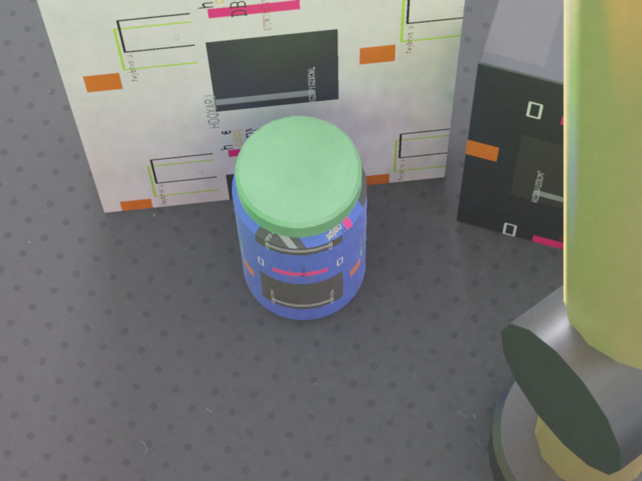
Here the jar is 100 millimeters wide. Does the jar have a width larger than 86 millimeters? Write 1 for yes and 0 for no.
1
